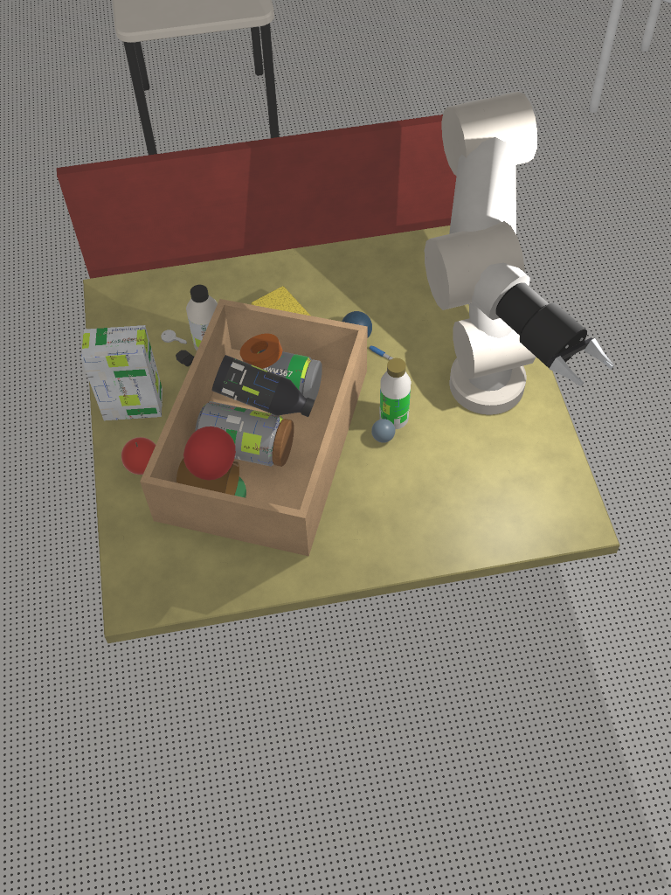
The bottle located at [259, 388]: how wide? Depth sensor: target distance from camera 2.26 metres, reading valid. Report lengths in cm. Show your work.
Depth = 226.0 cm, as given
Opposite edges: (257, 408), (271, 372)
Size in the image = √((271 - 257)² + (408 - 372)²) = 39 px
Focal length ≈ 1010 px
Actual size = depth · size in the image / focal length = 226.0 · 39 / 1010 = 8.7 cm
